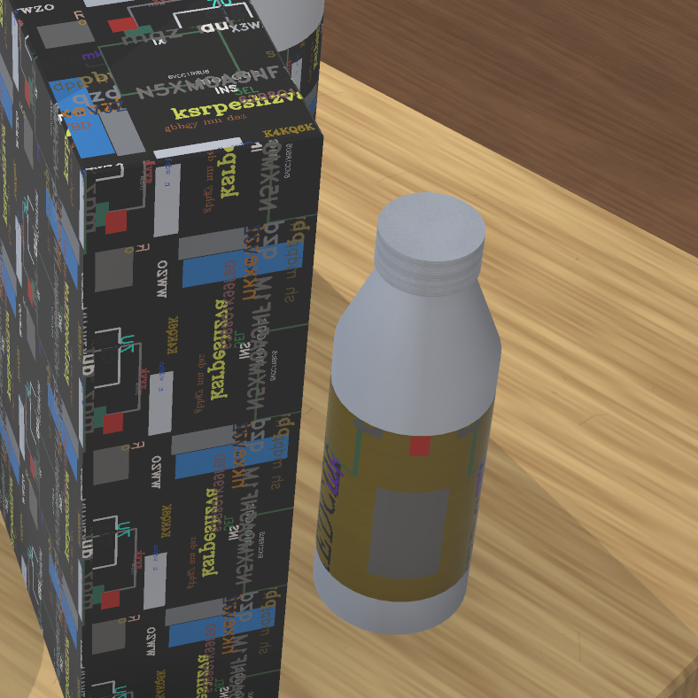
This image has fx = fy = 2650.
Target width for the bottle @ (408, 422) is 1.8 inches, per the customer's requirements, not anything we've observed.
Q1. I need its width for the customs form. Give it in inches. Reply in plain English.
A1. 1.9 inches

